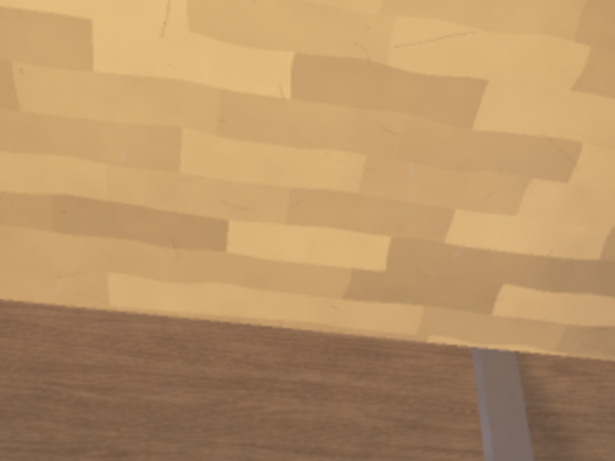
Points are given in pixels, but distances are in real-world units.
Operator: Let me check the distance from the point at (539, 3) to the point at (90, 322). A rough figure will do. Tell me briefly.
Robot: Somewhere around 60 inches.
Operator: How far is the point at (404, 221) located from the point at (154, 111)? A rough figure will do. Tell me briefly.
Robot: Just about 6 inches.
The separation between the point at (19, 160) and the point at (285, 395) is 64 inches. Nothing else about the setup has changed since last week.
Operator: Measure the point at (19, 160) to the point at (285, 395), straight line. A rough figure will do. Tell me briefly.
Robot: Straight line: 64 inches.
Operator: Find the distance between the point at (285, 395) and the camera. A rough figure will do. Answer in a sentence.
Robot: It's 82 inches away.
